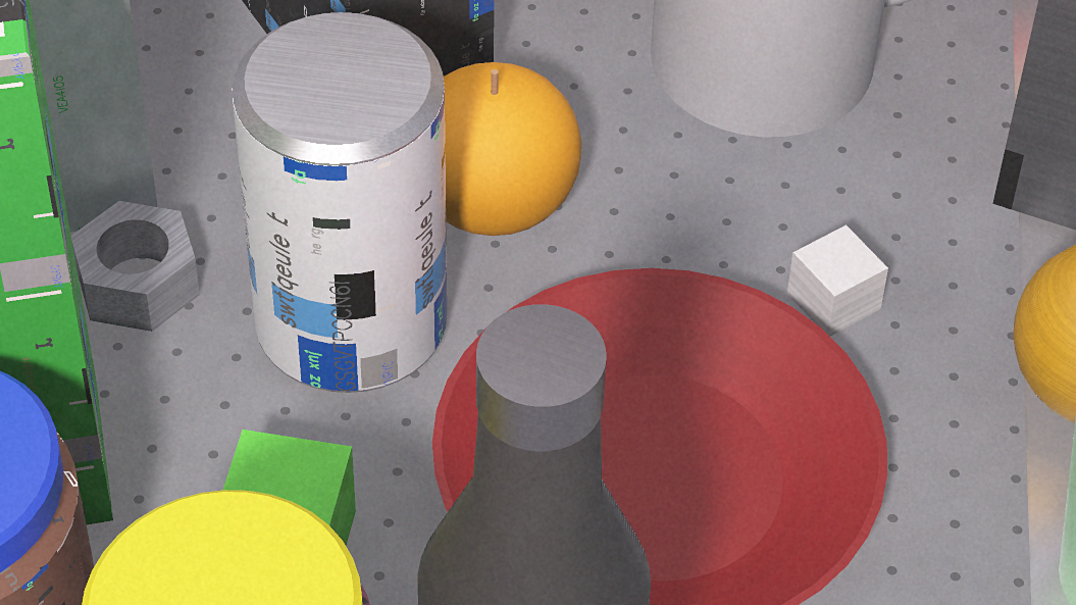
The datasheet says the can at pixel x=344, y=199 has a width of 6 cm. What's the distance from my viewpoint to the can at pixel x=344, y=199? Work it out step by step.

Actual size ≈ 6.0 cm (as stated)
Endpoints: (242, 204), (444, 200)
Size in pixels = √((444 − 242)² + (204 − 200)²) = 202 px
Focal length ≈ 2550 px
Depth = focal length × actual size / size in pixels = 2550 × 6.0 / 202 = 75.7 cm
